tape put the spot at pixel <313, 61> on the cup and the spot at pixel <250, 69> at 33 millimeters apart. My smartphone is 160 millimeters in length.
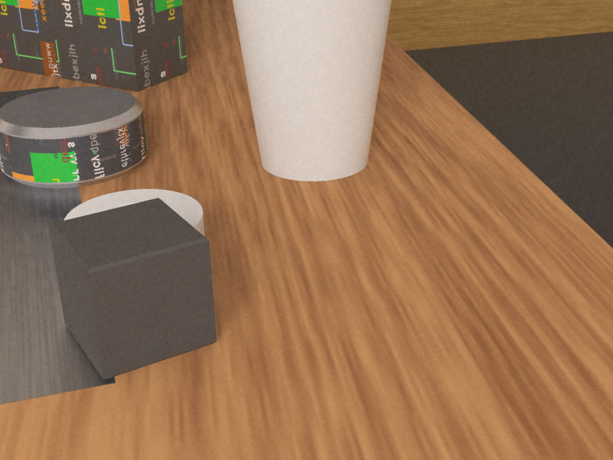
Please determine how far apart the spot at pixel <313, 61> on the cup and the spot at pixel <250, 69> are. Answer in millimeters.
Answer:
33
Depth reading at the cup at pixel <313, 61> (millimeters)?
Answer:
354
